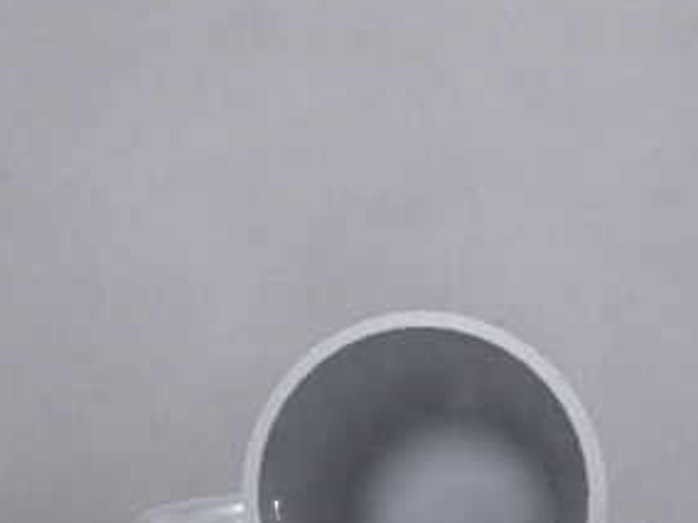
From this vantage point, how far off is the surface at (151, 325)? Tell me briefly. Roughly 25.7 cm.
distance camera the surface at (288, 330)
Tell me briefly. Somewhere near 24.8 cm.
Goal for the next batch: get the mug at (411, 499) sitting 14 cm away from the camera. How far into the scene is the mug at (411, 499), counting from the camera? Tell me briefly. Estimated at 21.9 cm.
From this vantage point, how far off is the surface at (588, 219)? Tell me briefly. Around 24.4 cm.
